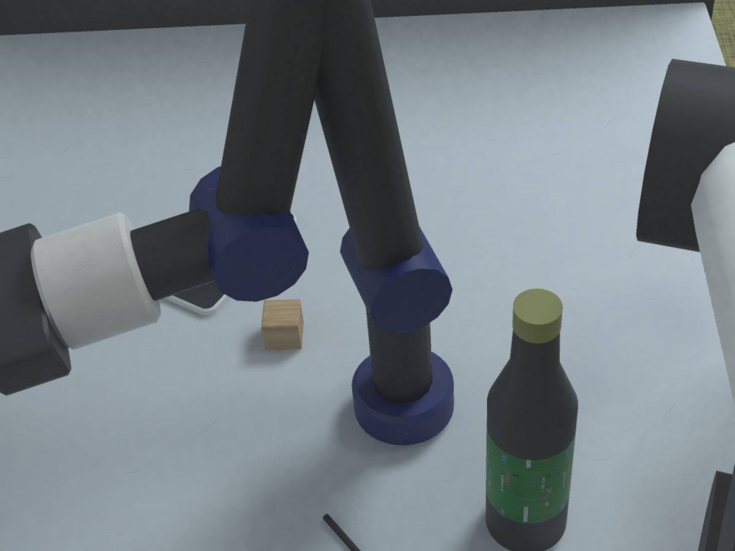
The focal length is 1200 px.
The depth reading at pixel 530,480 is 0.8 m.
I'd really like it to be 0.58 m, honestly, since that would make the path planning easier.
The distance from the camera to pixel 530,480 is 0.8 m.
